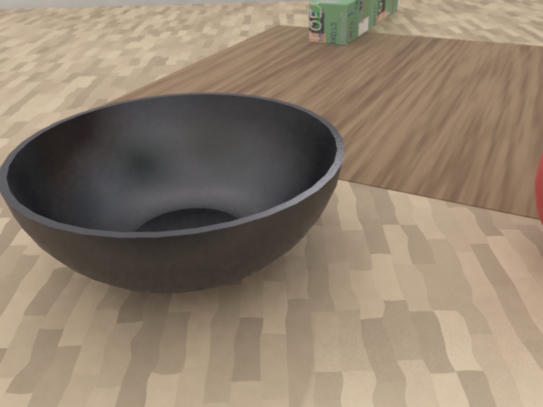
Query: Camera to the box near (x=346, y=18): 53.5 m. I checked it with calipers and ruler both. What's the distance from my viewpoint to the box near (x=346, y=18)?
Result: About 53.5 cm, going by the photo. Is 53.5 m a typo?
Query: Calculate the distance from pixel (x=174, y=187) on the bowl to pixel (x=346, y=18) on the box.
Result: 33.8 cm
